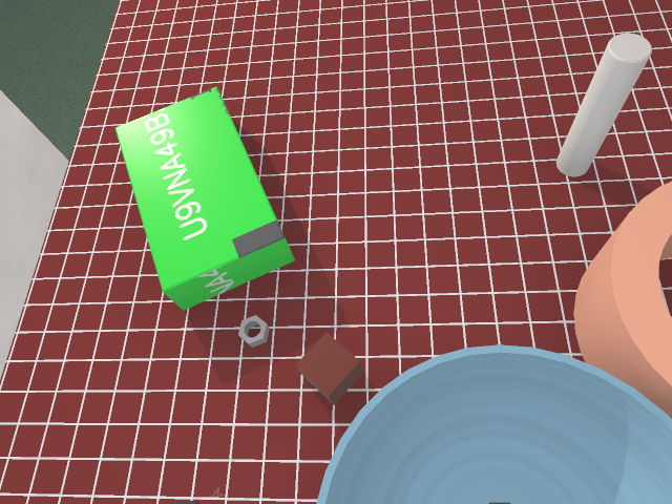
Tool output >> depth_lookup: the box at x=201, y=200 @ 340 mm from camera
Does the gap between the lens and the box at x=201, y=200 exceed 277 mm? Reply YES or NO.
YES.
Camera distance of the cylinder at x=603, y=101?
290 mm.
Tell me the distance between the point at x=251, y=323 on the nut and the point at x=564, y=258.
207 mm.
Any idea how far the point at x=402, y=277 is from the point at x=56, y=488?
247 mm.
